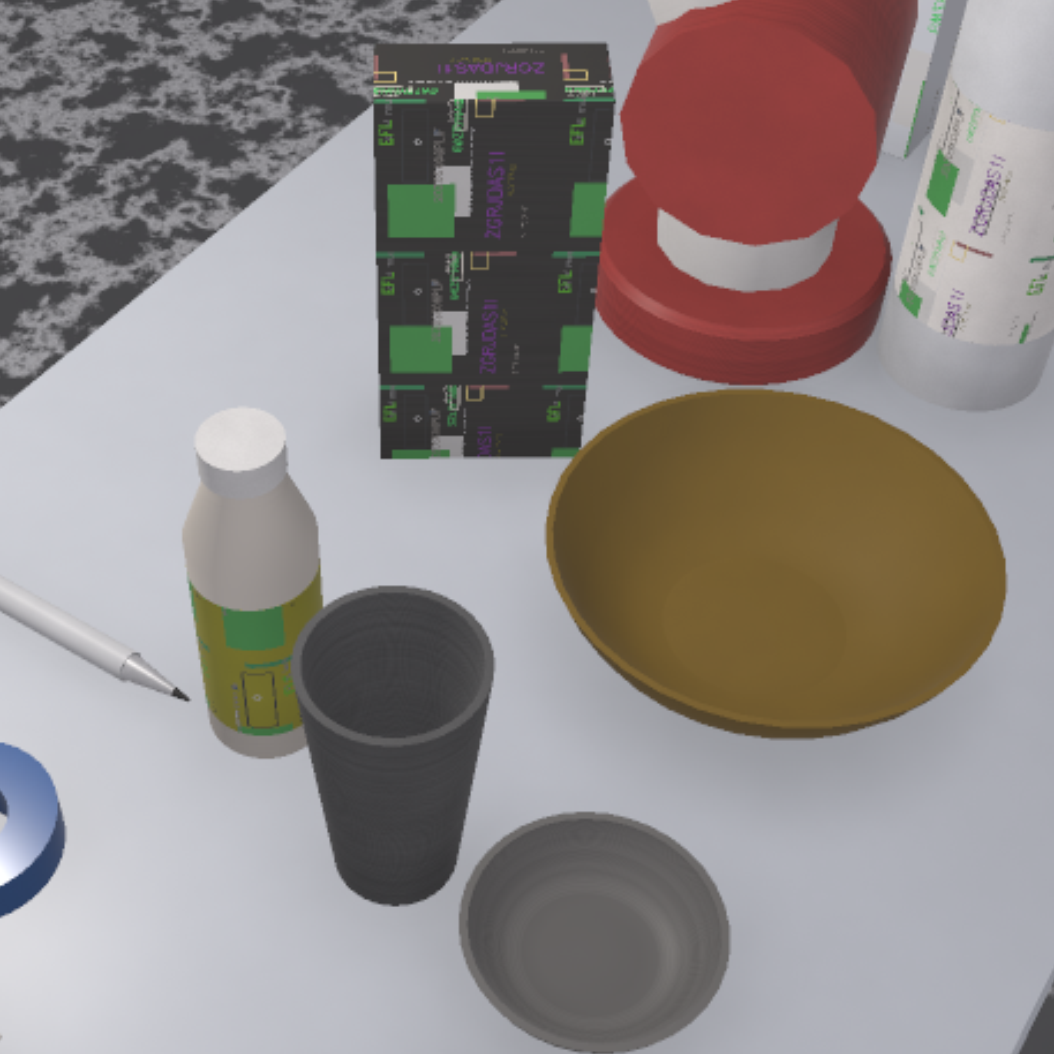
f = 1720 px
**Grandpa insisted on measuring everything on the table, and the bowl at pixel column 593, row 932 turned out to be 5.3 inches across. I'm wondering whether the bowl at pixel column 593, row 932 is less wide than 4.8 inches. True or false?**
false

